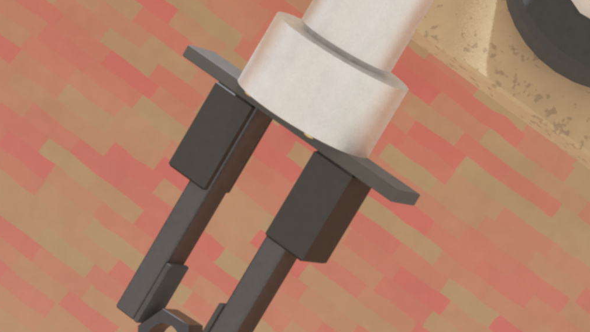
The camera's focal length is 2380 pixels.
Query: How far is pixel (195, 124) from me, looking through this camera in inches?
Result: 41.3 inches
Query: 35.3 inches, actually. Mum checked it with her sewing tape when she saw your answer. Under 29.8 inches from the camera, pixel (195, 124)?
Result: no
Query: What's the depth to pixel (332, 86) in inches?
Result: 33.8 inches
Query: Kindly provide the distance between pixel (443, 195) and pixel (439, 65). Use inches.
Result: 4.1 inches
